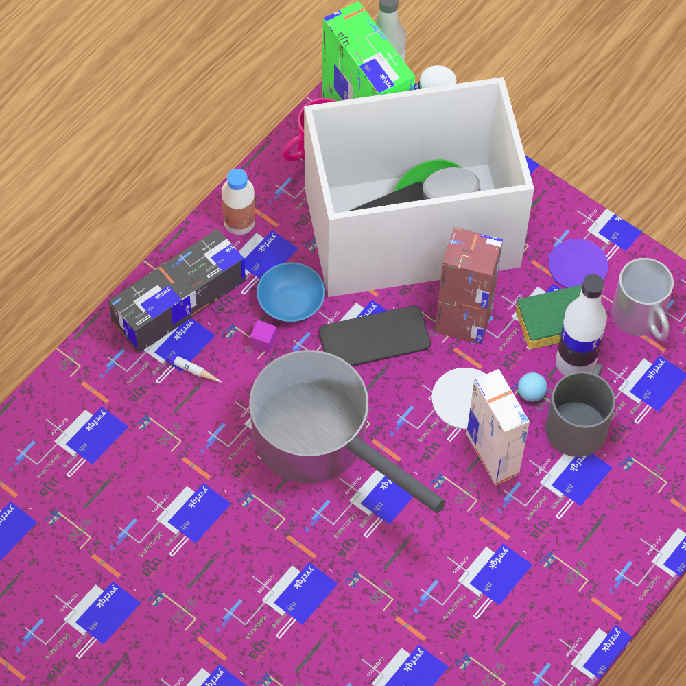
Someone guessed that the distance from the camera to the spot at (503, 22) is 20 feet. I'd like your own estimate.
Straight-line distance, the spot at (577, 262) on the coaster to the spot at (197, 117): 3.9 feet.
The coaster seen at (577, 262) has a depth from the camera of 10.8 feet.
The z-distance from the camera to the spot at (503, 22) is 14.4 feet.
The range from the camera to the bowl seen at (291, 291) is 10.7 feet.
